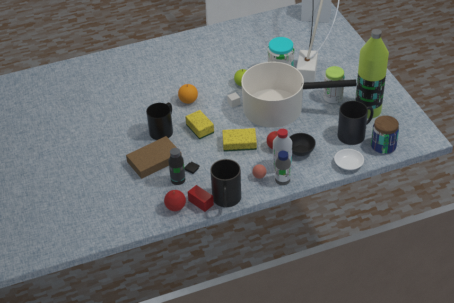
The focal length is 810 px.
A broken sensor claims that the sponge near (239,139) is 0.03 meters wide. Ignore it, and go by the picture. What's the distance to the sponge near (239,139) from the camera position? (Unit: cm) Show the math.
Real size ≈ 7.2 cm
Endpoints: (239, 128), (240, 150)
Apparent size = √((240 − 239)² + (150 − 128)²) = 22 px
Depth = focal length × real size ÷ apparent size = 810 × 7.2 ÷ 22 = 265.1 cm
